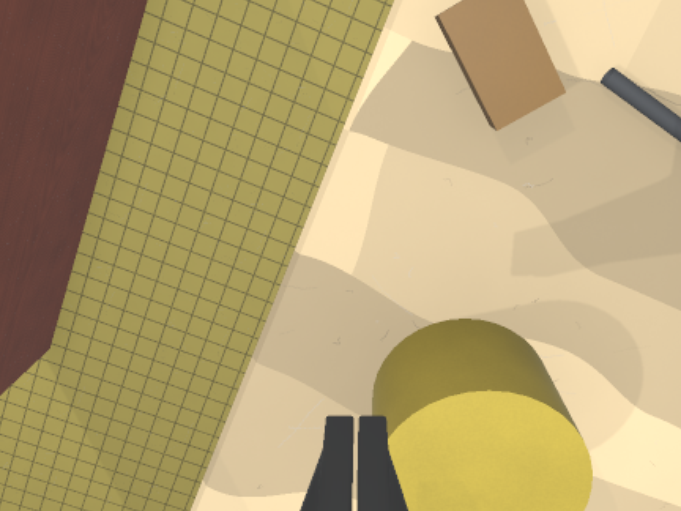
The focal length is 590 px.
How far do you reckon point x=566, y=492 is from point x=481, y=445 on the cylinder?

2.8 cm

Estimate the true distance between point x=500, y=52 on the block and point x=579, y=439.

10.2 cm

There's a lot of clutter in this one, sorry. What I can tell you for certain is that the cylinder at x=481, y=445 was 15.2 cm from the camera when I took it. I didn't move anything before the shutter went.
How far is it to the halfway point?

7.6 cm

